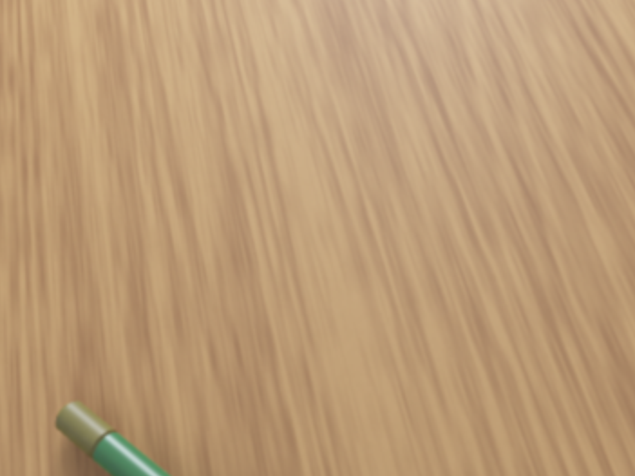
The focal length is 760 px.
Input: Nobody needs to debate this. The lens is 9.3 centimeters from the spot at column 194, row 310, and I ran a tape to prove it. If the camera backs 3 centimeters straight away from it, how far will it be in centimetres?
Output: 12.3 centimeters
